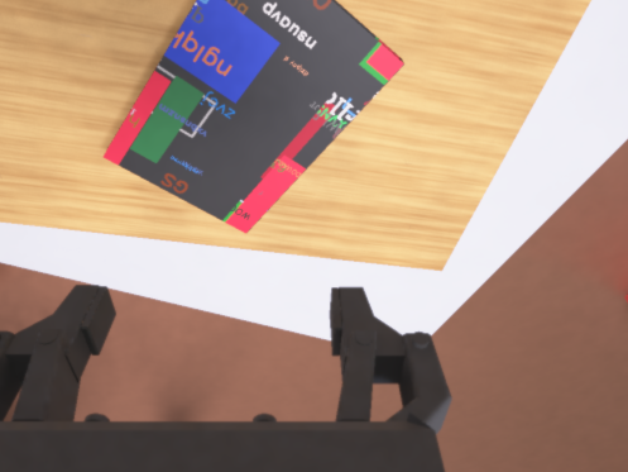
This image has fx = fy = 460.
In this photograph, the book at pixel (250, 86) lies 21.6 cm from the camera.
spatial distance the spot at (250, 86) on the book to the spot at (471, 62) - 10.7 cm
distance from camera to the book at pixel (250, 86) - 21.6 cm
